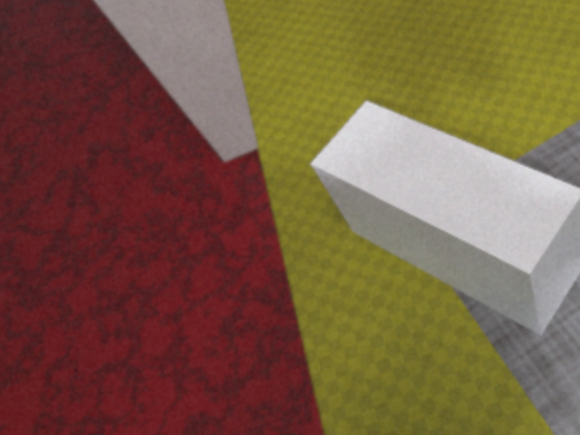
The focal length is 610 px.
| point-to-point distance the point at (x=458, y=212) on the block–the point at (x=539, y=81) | 8 inches |
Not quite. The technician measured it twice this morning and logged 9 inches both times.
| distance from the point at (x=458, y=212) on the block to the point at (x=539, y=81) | 9 inches |
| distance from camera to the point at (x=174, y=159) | 68 inches |
